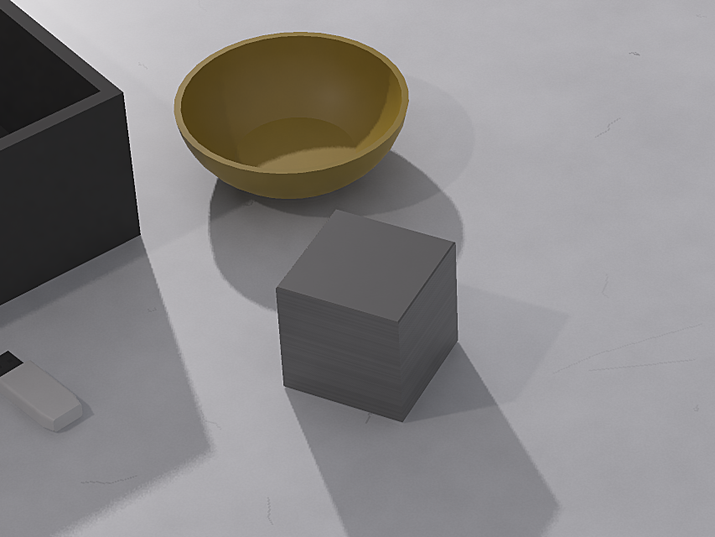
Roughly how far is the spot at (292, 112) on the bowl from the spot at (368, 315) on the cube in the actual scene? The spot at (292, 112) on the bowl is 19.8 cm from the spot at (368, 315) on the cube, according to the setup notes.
19.8 cm
